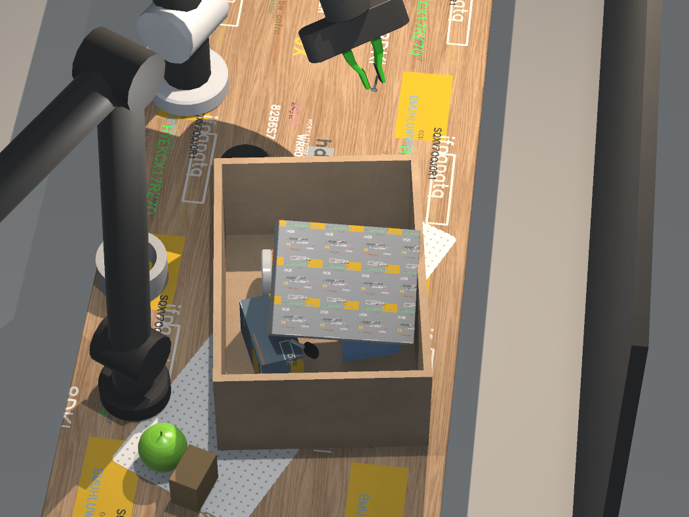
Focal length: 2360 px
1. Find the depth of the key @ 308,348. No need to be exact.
3.4 m
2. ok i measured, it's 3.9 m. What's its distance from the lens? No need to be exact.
3.9 m
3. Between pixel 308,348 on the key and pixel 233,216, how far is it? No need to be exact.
0.3 m
